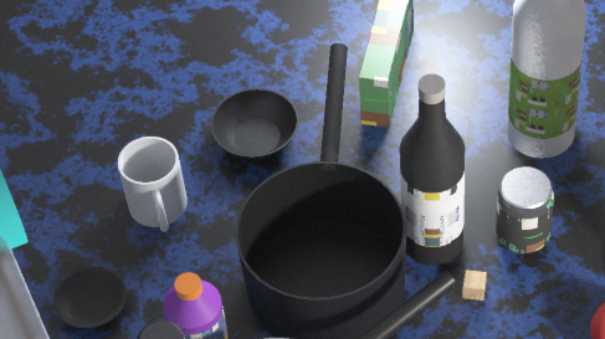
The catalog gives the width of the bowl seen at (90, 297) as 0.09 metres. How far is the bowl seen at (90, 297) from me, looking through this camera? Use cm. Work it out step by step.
Physical span ≈ 9.0 cm (your figure)
Edge pixels: (54, 297), (126, 297)
Apparent span = 126 − 54 = 72 px
Focal length ≈ 1680 px
Depth = focal length × physical span / apparent span = 1680 × 9.0 / 72 = 210.0 cm
